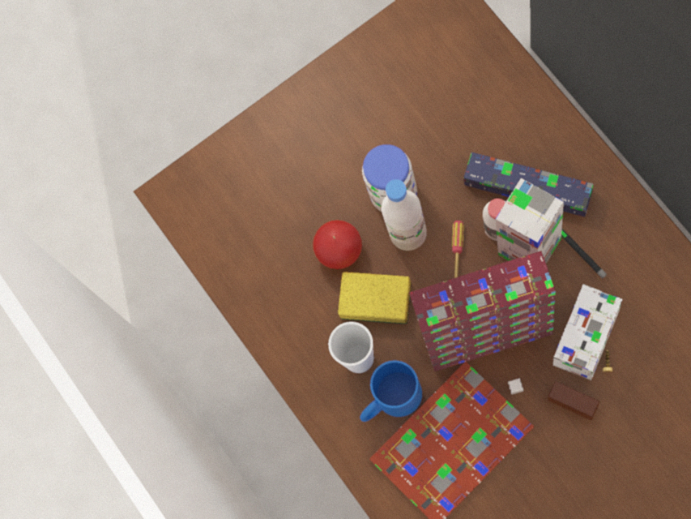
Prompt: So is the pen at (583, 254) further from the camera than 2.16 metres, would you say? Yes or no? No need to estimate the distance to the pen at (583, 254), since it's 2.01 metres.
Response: no

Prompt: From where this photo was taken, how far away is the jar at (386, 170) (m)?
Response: 1.96 metres

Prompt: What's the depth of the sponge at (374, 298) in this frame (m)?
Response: 2.01 metres

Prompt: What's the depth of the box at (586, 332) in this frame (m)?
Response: 1.93 metres

